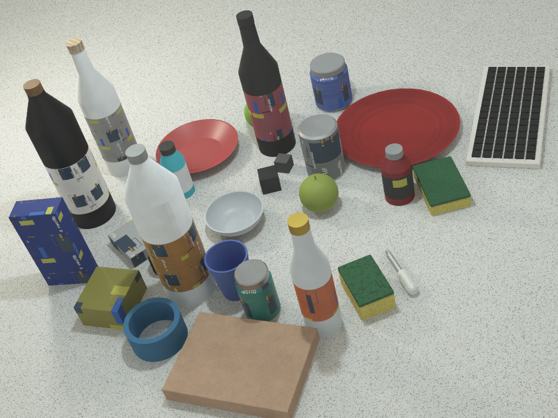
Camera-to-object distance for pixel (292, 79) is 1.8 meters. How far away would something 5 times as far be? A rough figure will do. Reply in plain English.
It works out to 9 meters.
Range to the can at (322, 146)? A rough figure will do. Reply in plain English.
The can at (322, 146) is at a depth of 1.5 meters.
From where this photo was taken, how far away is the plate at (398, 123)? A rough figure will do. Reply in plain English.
The plate at (398, 123) has a depth from the camera of 1.6 meters.
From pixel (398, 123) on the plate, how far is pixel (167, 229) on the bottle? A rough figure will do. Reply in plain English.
The straight-line distance between pixel (398, 123) on the plate and pixel (167, 229) on the bottle is 0.6 meters.
